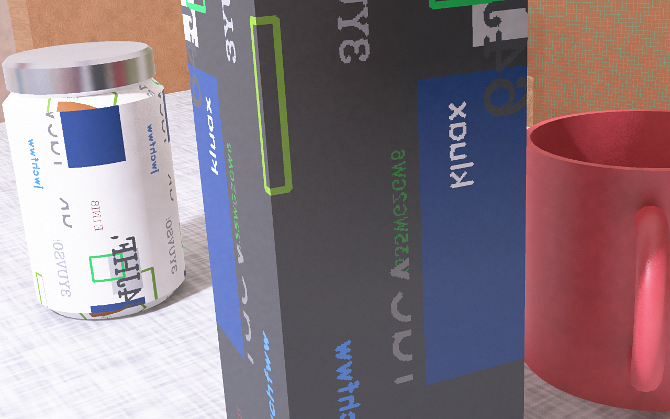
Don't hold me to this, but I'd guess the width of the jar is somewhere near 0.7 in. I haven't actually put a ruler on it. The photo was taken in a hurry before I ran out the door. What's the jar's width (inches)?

roughly 2.8 in

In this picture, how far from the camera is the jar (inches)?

Around 15.4 in.

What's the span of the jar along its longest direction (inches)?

About 5.1 in, I think.

